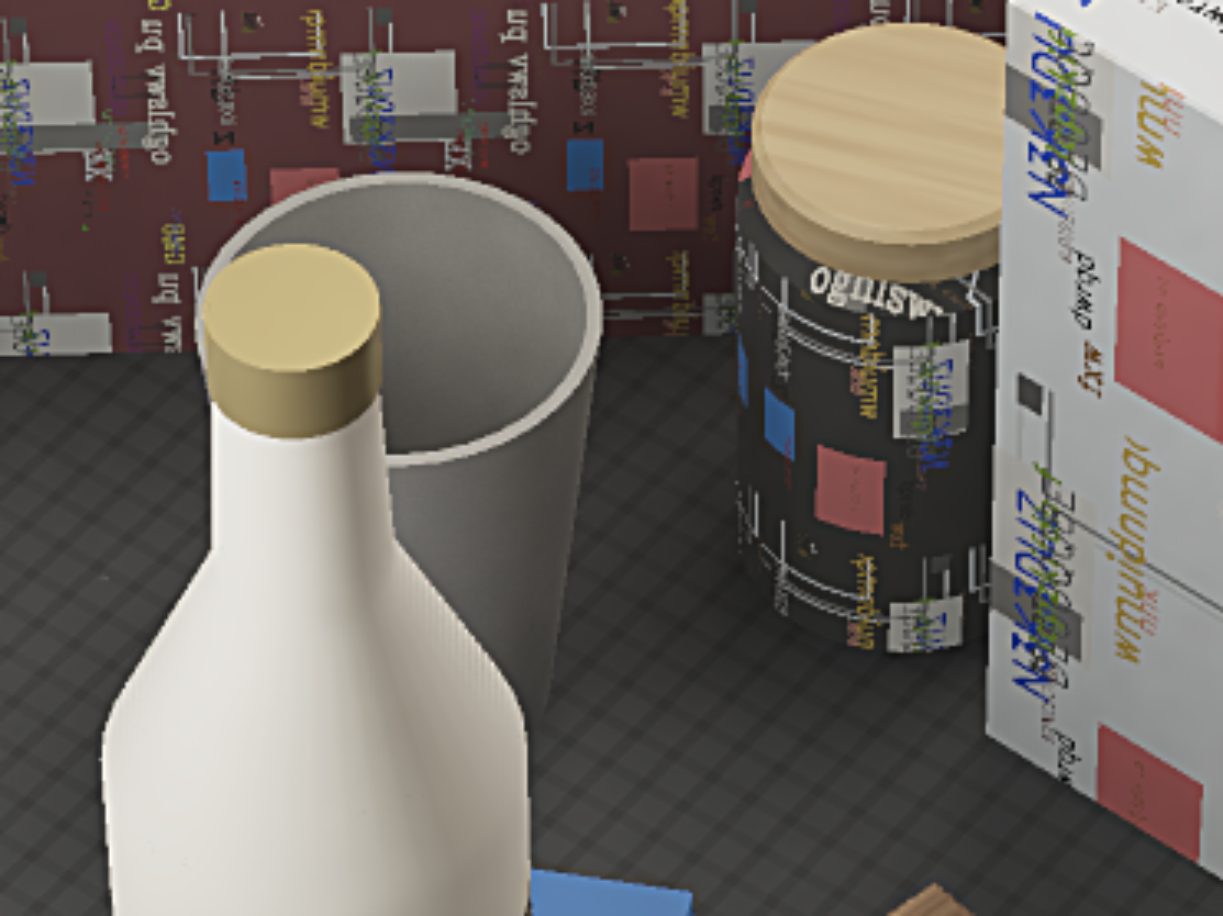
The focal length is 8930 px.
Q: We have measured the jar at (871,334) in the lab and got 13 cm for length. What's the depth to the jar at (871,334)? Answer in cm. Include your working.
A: Physical span = 13.0 cm (as stated)
Endpoints: (857, 643), (875, 27)
Apparent span = √((875 − 857)² + (643 − 27)²) = 616 px
Depth = focal length × physical span / apparent span = 8930 × 13.0 / 616 = 188.5 cm
